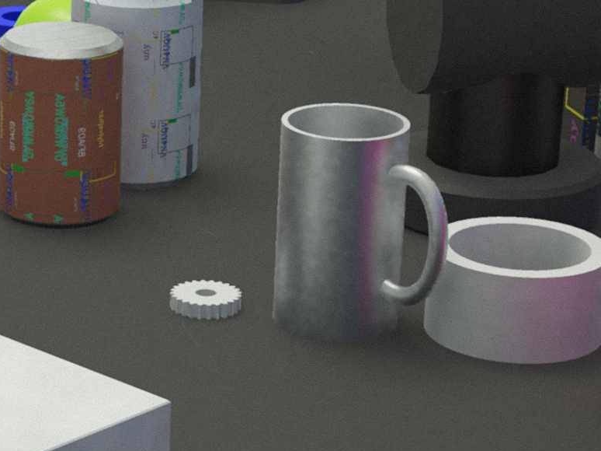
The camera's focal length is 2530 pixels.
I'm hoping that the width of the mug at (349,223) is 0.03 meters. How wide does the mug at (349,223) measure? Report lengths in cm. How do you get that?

Distance ≈ 132.5 cm
Edges: (277, 220), (447, 227)
Apparent span = sqrt((447 - 277)^2 + (227 - 220)^2) = 170 px
True span = distance * apparent span / focal length = 132.5 * 170 / 2530 = 8.9 cm
